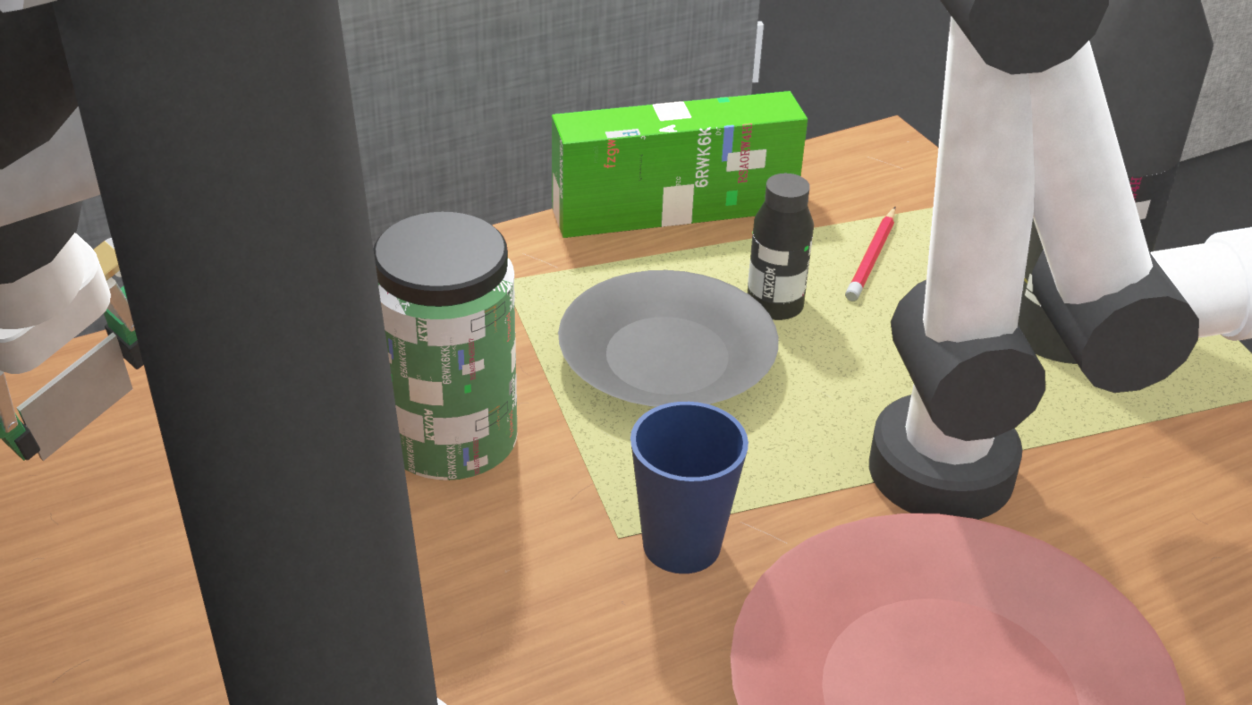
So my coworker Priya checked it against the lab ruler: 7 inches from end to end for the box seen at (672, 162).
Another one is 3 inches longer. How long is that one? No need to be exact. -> 10 inches
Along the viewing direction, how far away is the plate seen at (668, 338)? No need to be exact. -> 39 inches
